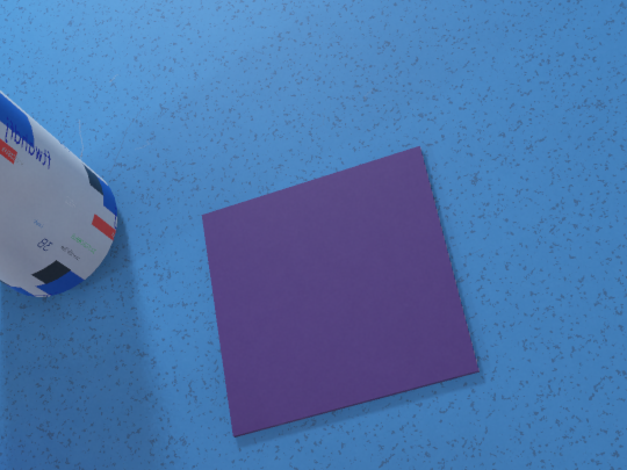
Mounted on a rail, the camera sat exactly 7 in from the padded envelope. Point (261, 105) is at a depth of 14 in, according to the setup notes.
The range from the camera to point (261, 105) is 14 in.
